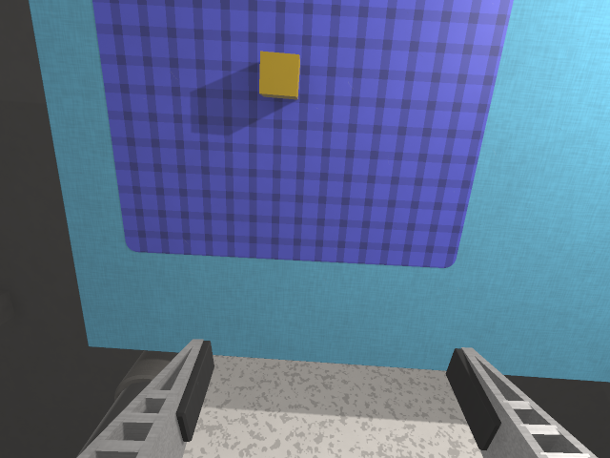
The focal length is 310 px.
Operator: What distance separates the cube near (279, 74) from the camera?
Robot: approximately 0.266 metres
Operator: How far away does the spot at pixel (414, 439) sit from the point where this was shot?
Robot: approximately 0.507 metres
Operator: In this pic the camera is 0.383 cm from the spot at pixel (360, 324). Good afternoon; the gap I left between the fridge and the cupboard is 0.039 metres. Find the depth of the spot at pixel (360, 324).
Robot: 0.383 cm can't be right. It looks like about 0.383 metres.
